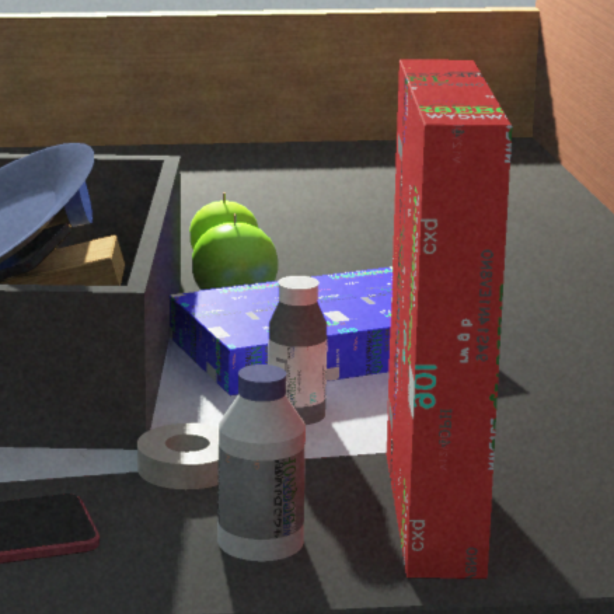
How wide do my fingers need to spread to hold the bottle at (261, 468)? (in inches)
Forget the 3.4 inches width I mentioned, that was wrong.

2.1 inches

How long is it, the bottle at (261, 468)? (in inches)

4.9 inches

